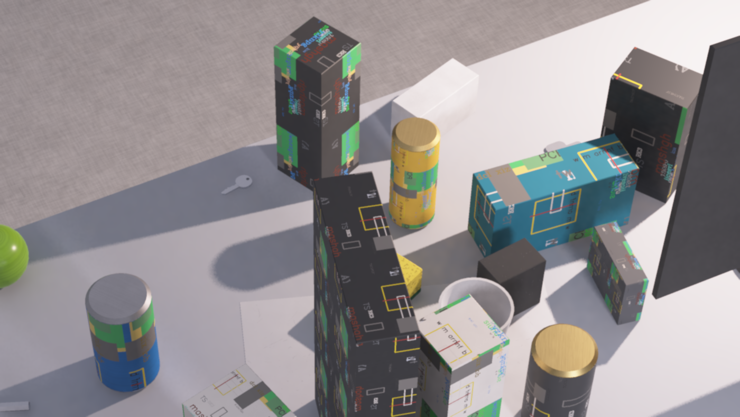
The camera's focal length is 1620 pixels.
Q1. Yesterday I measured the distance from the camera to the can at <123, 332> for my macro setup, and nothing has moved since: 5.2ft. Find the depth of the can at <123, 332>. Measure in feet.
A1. 5.2ft

